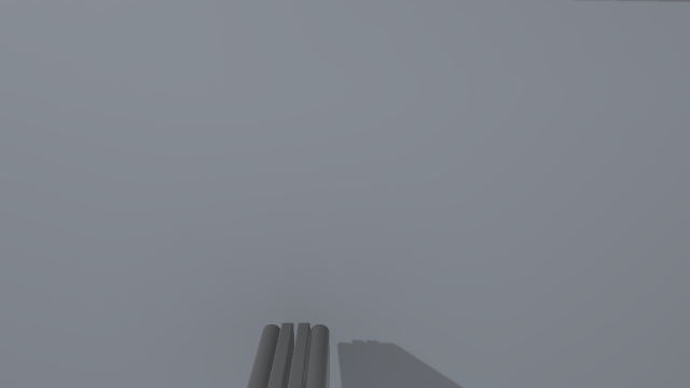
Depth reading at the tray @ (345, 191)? Estimated at 9.9cm.
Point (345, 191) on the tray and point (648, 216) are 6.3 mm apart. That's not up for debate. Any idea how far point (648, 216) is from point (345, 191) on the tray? That 6.3 mm doesn't fit this picture. I'd estimate 6.3cm.
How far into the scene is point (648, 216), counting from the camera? Approximately 10.2cm.
